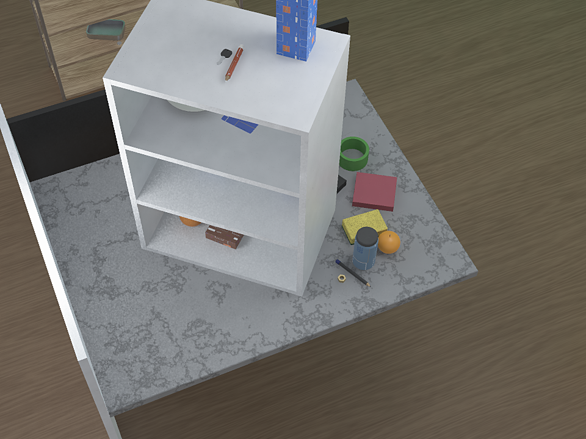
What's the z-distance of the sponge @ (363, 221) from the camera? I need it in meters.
2.59 metres
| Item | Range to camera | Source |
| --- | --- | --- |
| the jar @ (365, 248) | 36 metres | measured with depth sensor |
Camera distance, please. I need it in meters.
About 2.44 metres, going by the photo. Is 36 metres a typo?
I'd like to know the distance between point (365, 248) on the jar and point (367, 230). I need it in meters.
0.05 metres
